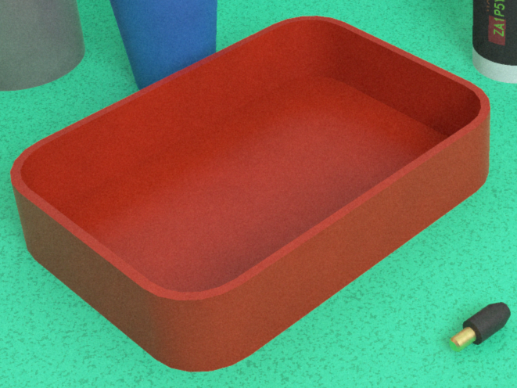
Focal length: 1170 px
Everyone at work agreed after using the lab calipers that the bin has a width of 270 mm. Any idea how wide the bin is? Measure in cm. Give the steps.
Real size = 27.0 cm (as stated)
There's nothing to calculate: the width is 27.0 cm.
